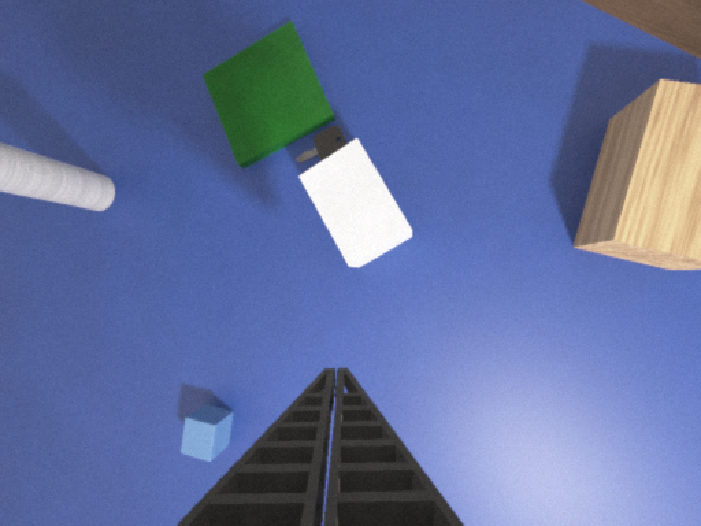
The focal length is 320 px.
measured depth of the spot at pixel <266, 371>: 25.9 centimetres
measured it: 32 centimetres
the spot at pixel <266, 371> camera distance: 32 centimetres
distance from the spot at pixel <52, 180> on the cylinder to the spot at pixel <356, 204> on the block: 29.4 centimetres
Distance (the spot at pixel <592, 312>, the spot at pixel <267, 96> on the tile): 35.8 centimetres
